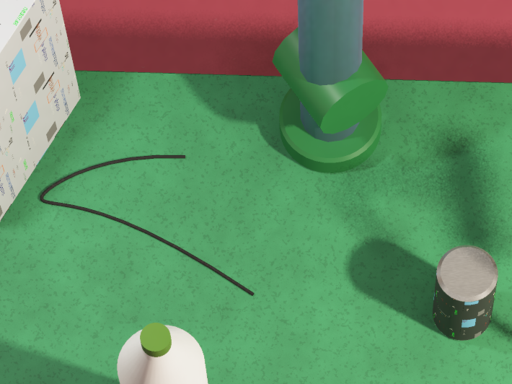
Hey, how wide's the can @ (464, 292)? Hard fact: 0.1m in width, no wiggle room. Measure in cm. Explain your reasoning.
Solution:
Real size = 10.0 cm (as stated)
Answer: 10.0 cm
